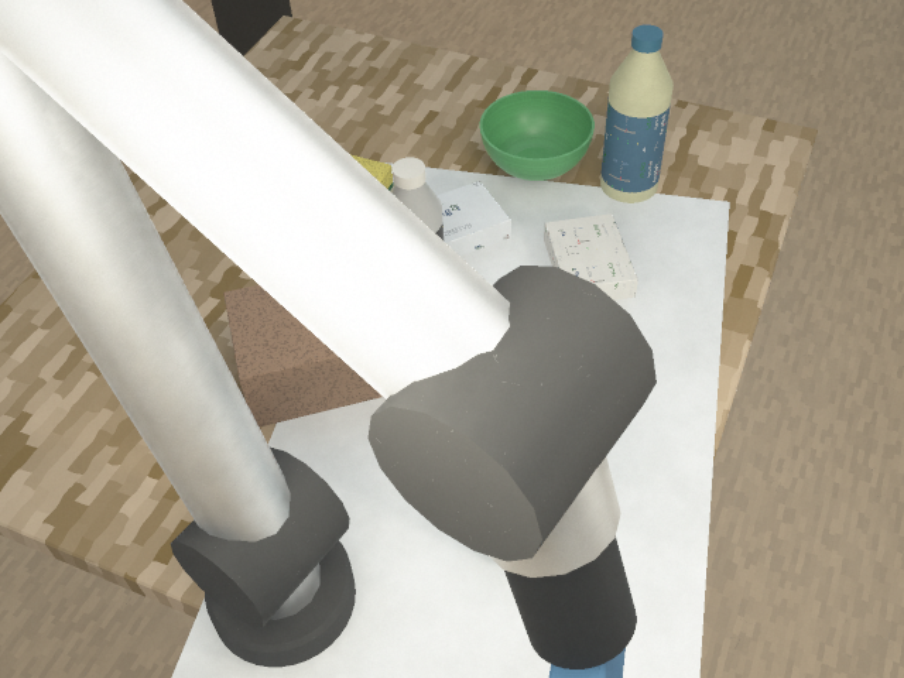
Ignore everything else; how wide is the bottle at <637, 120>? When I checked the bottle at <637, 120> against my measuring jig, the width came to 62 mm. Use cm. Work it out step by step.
Real size = 6.2 cm (as stated)
Answer: 6.2 cm
